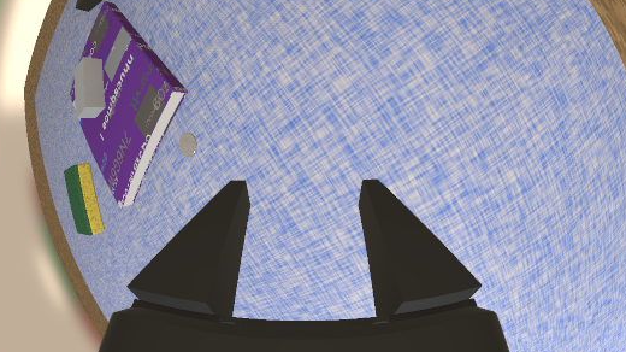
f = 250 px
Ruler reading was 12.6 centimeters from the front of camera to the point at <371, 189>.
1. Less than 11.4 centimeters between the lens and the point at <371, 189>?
No.
